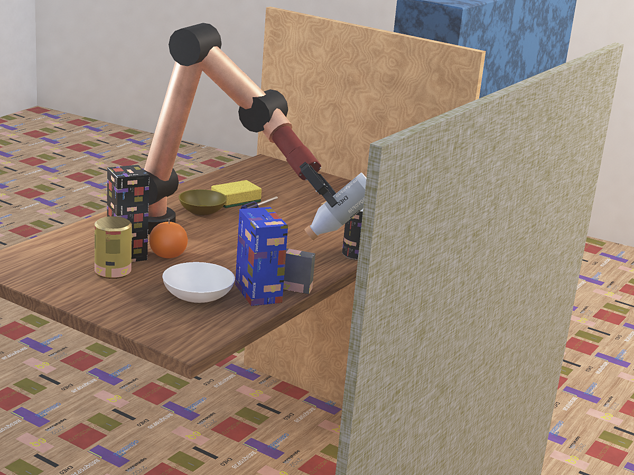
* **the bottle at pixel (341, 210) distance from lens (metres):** 2.18
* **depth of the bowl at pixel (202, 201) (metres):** 2.58
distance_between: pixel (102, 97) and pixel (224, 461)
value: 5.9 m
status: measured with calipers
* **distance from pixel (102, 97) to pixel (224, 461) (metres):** 5.9
